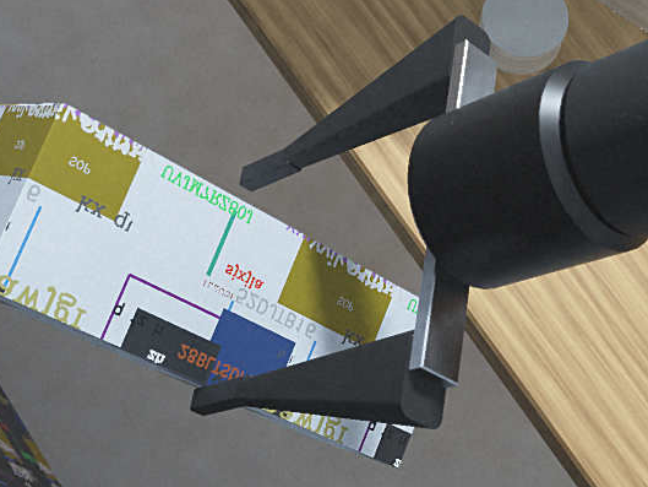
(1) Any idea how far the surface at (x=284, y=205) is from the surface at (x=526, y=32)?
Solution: about 31.8 inches
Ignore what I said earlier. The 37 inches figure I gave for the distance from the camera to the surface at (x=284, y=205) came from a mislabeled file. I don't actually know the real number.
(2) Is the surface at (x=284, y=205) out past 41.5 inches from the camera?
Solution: yep
